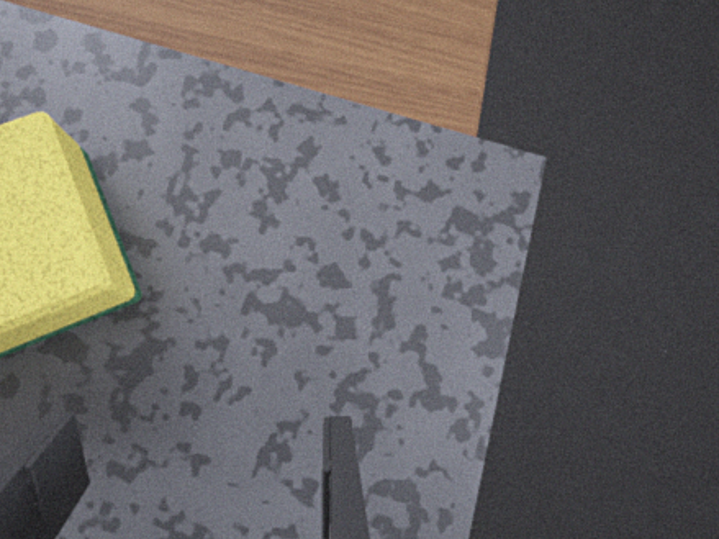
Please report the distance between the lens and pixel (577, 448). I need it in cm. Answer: 84.5 cm.
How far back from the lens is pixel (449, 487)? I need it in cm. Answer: 15.8 cm.
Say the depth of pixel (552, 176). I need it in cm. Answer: 94.1 cm.
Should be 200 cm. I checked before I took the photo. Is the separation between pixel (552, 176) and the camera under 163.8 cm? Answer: No.
